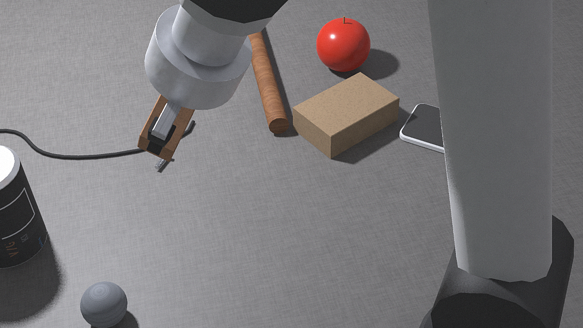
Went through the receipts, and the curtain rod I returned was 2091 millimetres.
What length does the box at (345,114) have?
116 millimetres

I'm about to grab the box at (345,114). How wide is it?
77 millimetres

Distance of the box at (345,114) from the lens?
849 millimetres

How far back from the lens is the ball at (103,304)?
659 millimetres

